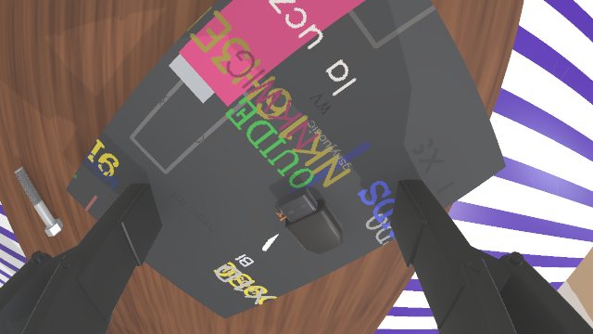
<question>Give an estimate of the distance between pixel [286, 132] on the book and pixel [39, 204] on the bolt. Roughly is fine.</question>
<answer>17 centimetres</answer>
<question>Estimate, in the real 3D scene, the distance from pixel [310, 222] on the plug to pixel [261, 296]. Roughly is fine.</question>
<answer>7 centimetres</answer>
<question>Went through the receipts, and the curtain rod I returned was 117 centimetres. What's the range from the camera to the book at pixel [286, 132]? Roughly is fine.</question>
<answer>10 centimetres</answer>
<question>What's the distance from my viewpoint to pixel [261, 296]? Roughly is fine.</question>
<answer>15 centimetres</answer>
